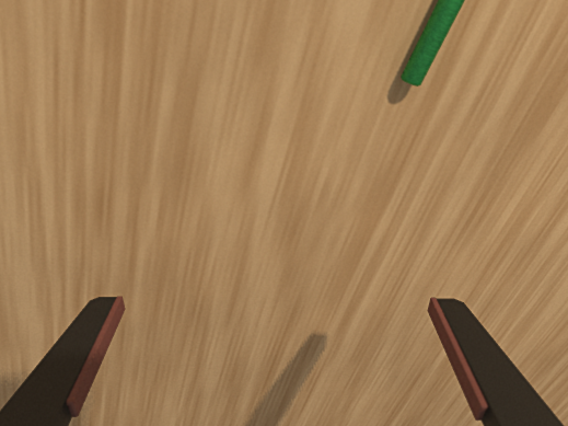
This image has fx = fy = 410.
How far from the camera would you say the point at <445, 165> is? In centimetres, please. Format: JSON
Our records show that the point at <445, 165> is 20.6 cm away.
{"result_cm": 20.6}
